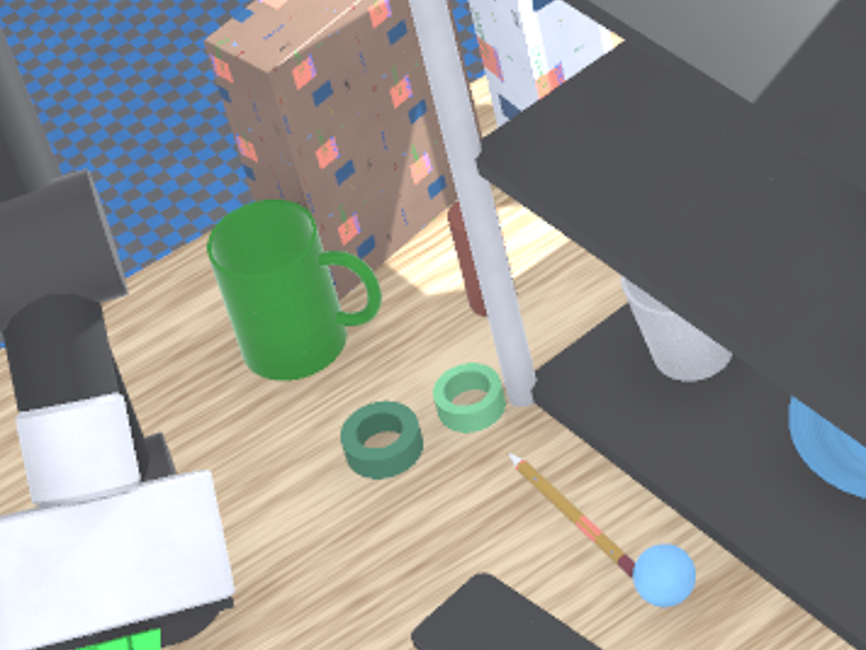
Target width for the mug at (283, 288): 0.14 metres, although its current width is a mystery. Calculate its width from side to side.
0.12 metres.
